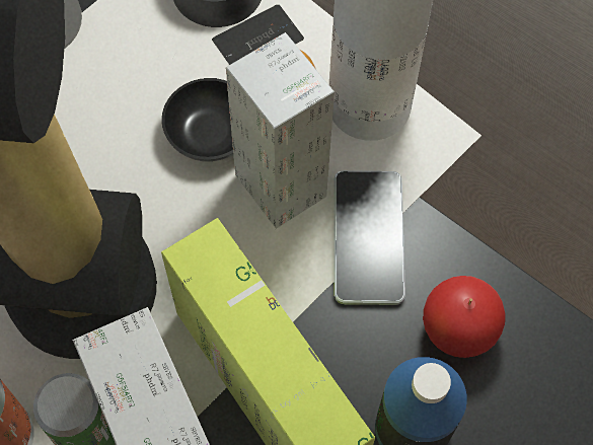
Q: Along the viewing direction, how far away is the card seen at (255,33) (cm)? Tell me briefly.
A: The camera sees the card seen at (255,33) at a depth of 122.6 cm.
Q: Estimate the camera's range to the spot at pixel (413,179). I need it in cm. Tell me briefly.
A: The spot at pixel (413,179) sits 115.6 cm from the camera.
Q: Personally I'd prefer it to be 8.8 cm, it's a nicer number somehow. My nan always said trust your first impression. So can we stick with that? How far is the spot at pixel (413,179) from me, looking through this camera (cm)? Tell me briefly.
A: The depth of the spot at pixel (413,179) is 115.6 cm.
